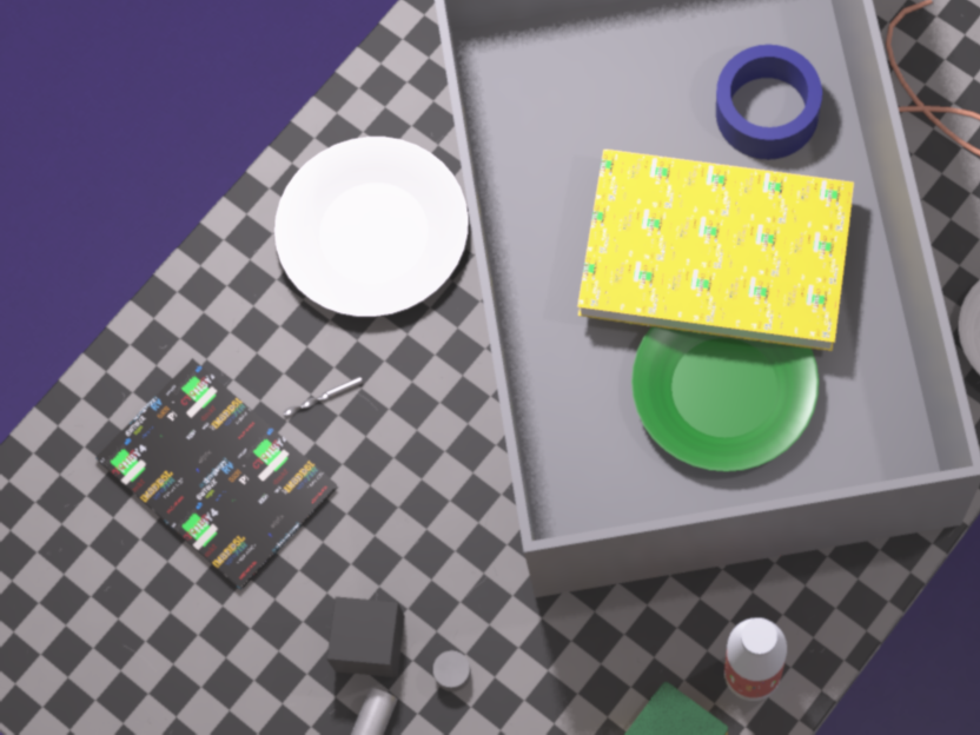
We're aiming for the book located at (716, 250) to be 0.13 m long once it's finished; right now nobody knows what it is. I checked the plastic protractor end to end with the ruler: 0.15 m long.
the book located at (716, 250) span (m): 0.24
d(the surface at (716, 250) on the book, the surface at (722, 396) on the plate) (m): 0.14
